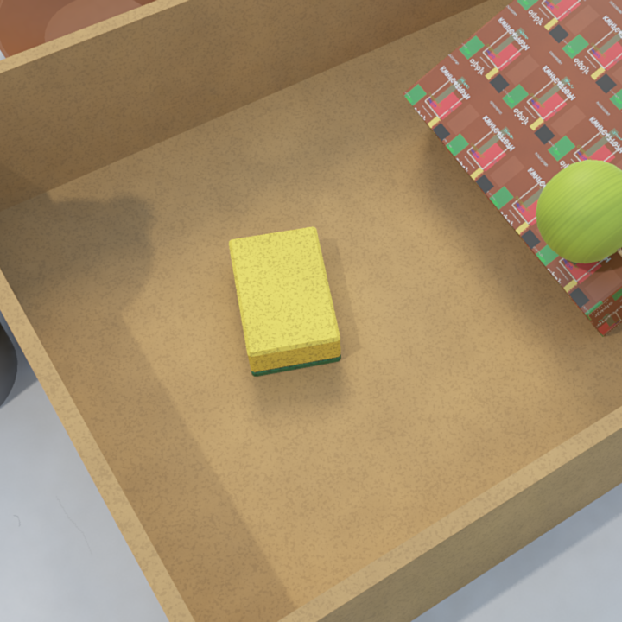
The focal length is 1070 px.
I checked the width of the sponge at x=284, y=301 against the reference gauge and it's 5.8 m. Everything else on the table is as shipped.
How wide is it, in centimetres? 5.8 m can't be right. It looks like about 5.8 centimeters.
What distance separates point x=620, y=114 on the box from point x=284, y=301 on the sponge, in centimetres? Approx. 24.9 centimeters
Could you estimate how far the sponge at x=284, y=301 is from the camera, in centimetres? Approx. 68.2 centimeters
